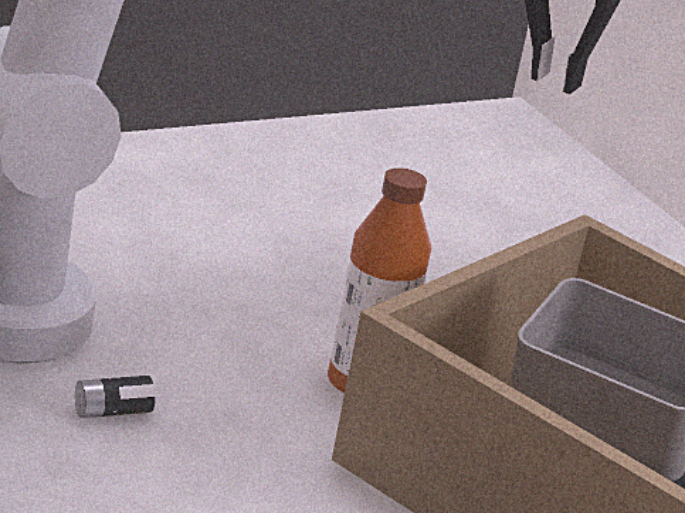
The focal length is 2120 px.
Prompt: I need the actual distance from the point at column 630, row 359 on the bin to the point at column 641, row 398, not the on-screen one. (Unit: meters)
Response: around 0.1 metres

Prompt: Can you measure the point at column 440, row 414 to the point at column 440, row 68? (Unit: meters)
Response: around 2.34 metres

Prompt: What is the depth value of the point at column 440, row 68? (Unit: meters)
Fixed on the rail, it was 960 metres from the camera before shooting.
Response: It looks closer to 3.68 metres, so I'd double-check that 960 metres.

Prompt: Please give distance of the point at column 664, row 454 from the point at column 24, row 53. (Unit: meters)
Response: around 0.5 metres

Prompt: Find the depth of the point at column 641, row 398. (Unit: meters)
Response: around 1.37 metres

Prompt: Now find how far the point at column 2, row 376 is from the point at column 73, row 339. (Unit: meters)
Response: around 0.06 metres

